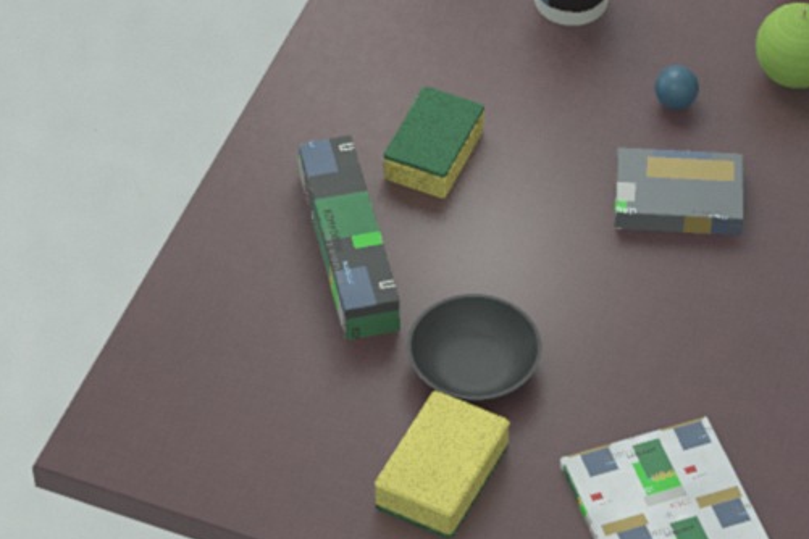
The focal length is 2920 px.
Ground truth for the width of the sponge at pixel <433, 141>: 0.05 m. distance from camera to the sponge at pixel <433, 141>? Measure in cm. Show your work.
Real size: about 5.0 cm (given)
Opposite edges: (402, 123), (465, 159)
Size in the image = sqrt((465 - 402)^2 + (159 - 123)^2) = 73 px
Depth = focal length * real size / size in the image = 2920 * 5.0 / 73 = 200.0 cm
